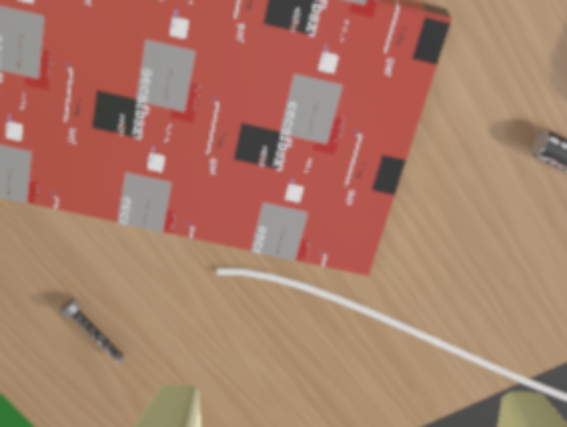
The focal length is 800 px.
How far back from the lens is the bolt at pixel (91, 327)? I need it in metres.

0.439 m

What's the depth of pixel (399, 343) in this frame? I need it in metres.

0.444 m

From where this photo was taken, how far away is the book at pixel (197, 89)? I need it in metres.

0.357 m

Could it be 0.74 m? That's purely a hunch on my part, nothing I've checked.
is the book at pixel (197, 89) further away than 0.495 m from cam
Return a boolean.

false

